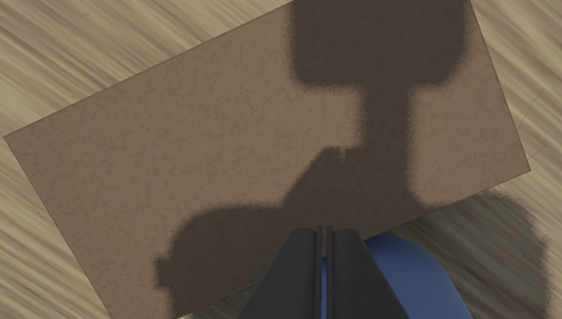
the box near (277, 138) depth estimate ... 187 mm
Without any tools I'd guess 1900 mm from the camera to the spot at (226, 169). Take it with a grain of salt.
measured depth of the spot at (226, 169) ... 191 mm
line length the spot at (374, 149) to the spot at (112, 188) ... 94 mm
